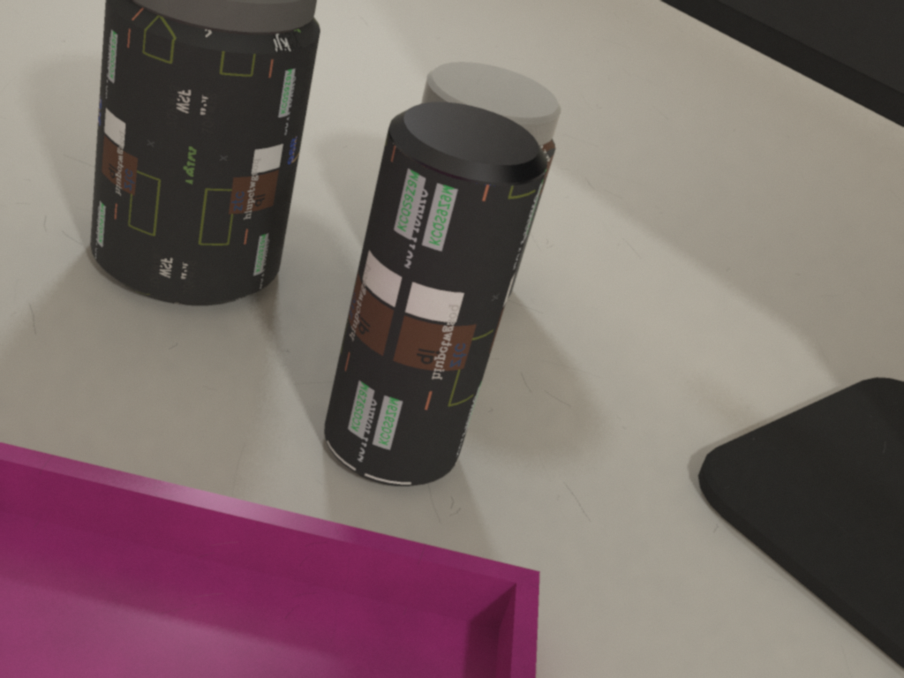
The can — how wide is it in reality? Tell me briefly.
The width of the can is 5.1 centimeters.

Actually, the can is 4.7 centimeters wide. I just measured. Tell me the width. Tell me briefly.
Width-wise, the can comes in at 4.7 centimeters.

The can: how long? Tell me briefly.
The span of the can along its longest direction is 12.8 centimeters.

